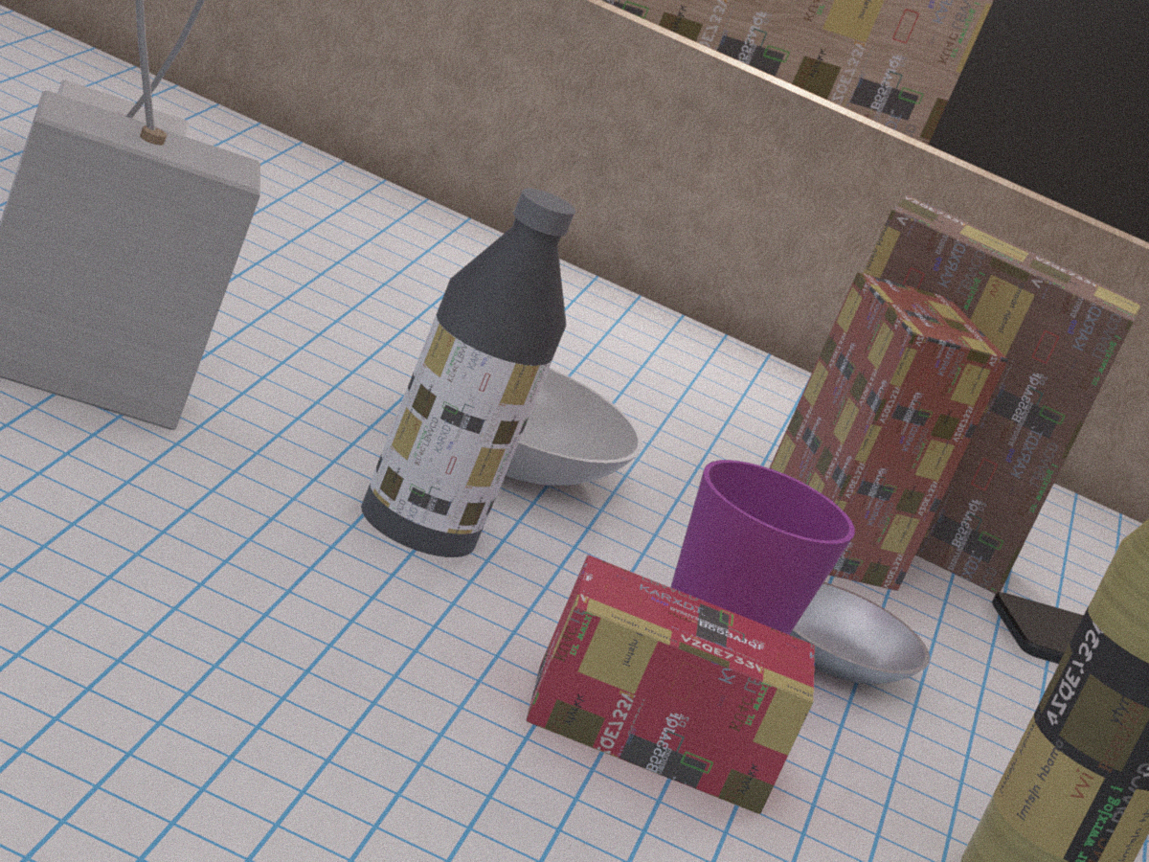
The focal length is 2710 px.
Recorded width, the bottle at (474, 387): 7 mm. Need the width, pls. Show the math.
7 mm can't be right, so I'll go by the picture.
Distance from the camera ≈ 144.0 cm
Opposite edges: (422, 347), (538, 394)
Span in the image = sqrt((538 - 422)^2 + (394 - 347)^2) = 125 px
Actual span = distance from the camera * span in the image / focal length = 144.0 * 125 / 2710 = 6.6 cm
